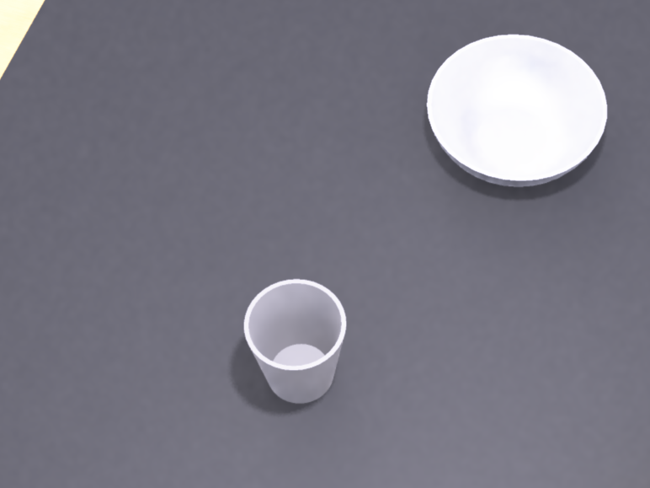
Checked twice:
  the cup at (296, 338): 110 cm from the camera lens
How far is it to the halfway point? 55 cm
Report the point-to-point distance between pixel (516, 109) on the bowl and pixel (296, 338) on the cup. About 28.6 cm
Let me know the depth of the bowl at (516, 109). About 121.3 cm
